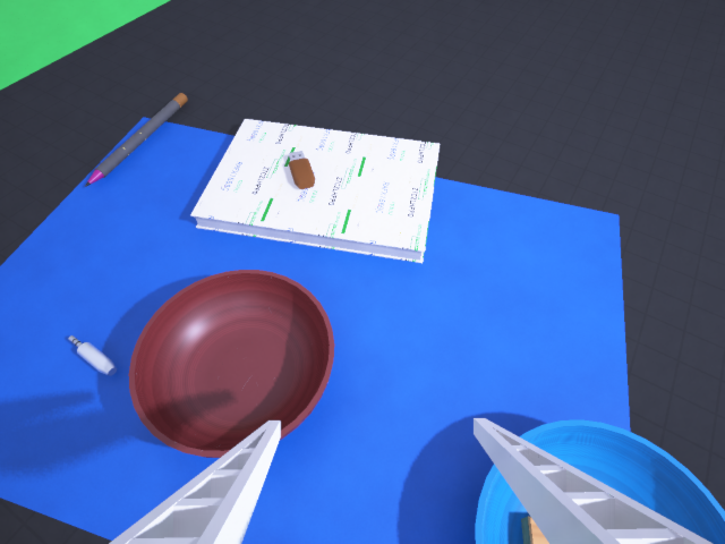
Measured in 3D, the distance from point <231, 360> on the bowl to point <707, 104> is 52 centimeters.
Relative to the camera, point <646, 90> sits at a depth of 47 centimeters.
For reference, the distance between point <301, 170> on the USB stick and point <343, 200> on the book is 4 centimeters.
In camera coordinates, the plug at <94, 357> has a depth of 26 centimeters.
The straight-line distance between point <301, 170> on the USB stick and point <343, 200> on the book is 4 centimeters.
